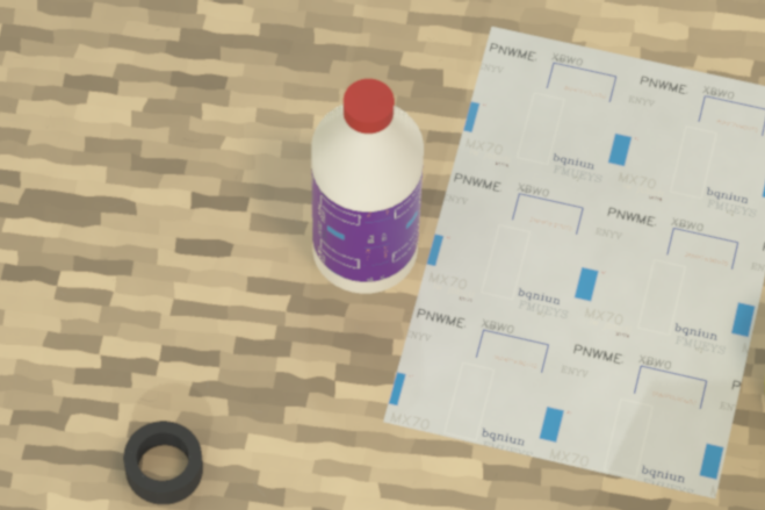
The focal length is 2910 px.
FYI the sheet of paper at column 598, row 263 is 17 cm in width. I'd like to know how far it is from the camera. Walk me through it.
True size ≈ 17.0 cm (given)
Opposite edges: (437, 222), (760, 296)
Size in the image = √((760 − 437)² + (296 − 222)²) = 331 px
Depth = focal length × true size / size in the image = 2910 × 17.0 / 331 = 149.5 cm
